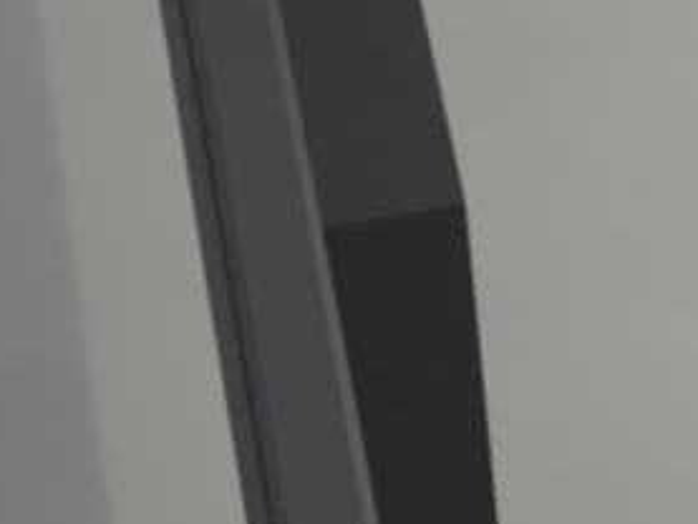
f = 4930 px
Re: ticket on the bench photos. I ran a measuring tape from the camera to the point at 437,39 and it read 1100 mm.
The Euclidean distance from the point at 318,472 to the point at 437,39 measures 703 mm.
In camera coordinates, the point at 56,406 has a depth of 1035 mm.
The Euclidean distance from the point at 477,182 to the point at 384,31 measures 376 mm.
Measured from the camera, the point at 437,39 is 1100 mm away.
